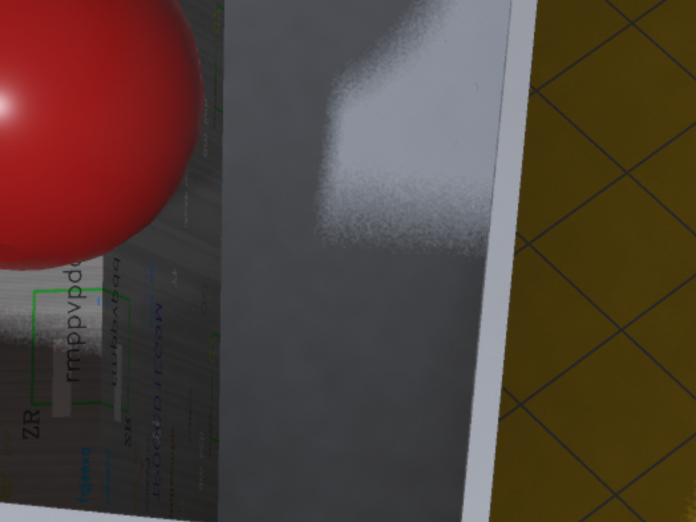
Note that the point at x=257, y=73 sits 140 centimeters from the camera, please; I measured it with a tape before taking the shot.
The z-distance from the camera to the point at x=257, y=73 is 140 centimeters.
